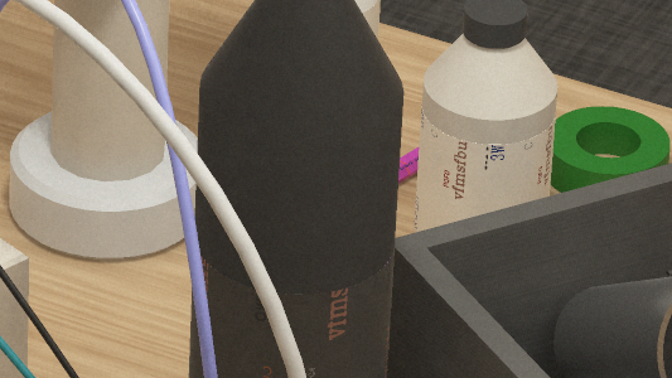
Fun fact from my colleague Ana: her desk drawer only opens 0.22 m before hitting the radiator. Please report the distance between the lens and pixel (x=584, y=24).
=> Maybe 4.32 m.
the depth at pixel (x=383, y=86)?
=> Pixel (x=383, y=86) sits about 2.47 m away.
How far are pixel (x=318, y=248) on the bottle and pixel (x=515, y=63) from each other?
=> Somewhere around 0.28 m.
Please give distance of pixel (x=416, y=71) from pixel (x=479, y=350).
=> About 0.42 m.
